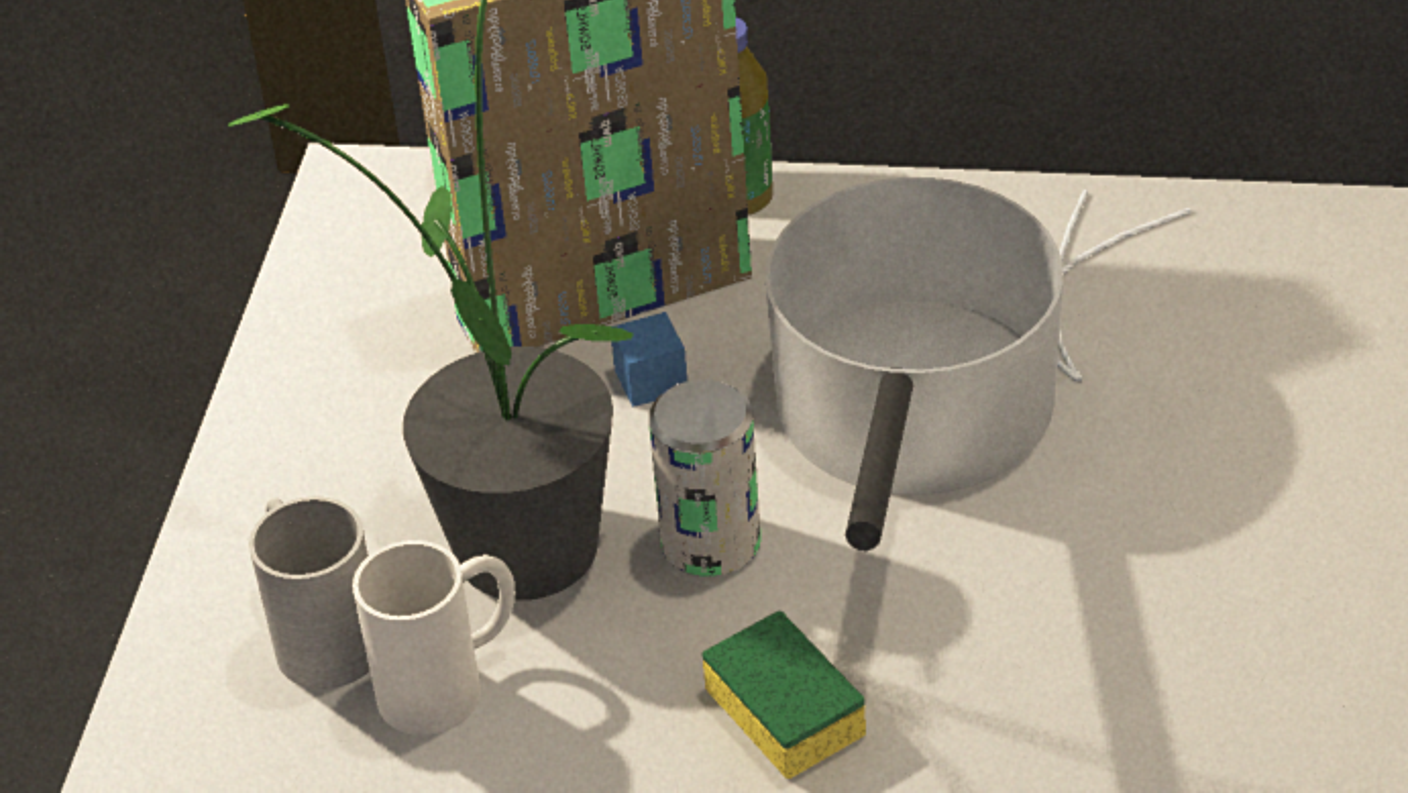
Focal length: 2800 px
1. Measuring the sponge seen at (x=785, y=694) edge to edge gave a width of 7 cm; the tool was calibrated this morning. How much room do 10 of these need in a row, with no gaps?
70 cm.
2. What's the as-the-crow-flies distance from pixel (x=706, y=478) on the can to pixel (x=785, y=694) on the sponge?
About 16 cm.
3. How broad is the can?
About 7 cm.
